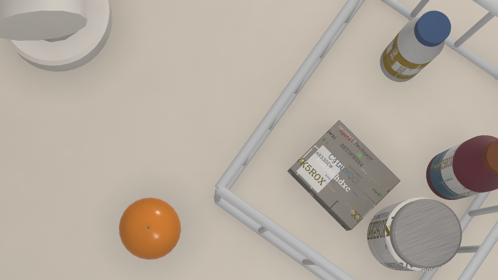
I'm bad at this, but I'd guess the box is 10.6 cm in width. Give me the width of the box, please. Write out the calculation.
Distance ≈ 83.9 cm
Opposite edges: (313, 145), (374, 206)
Span in pixels = sqrt((374 - 313)^2 + (206 - 145)^2) = 86 px
Focal length ≈ 830 px
Physical span = distance * span in pixels / focal length = 83.9 * 86 / 830 = 8.7 cm
